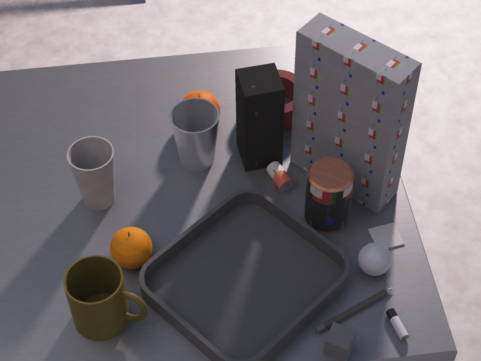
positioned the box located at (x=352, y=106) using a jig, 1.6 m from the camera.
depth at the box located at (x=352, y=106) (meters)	1.6
